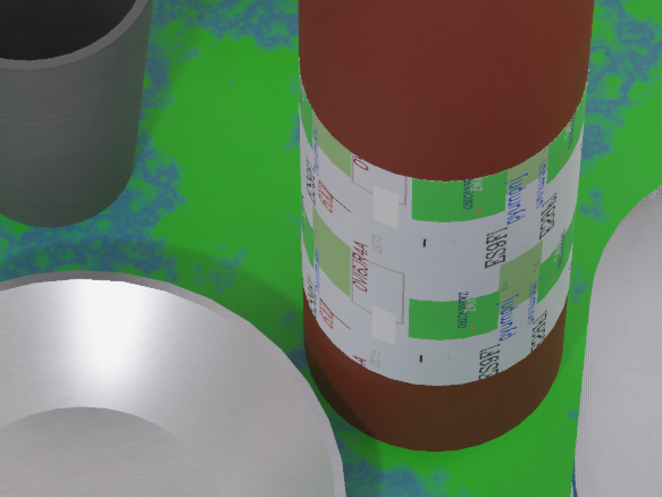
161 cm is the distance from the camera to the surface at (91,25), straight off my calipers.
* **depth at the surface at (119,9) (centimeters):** 158.6
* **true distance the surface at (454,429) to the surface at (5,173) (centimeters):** 19.4
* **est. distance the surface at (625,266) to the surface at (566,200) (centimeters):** 22
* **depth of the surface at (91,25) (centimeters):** 161
